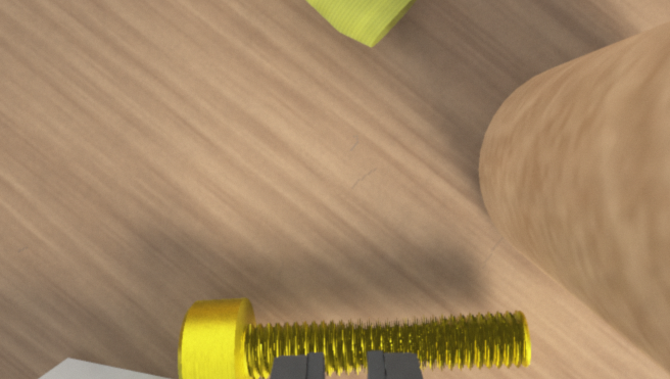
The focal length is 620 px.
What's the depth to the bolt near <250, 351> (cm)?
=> Around 10.8 centimetres
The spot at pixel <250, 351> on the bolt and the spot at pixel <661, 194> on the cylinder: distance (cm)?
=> Around 8.2 centimetres
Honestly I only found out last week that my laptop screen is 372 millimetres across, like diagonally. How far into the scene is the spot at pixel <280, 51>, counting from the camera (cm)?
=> Around 11.7 centimetres
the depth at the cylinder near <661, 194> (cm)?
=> Around 4.1 centimetres
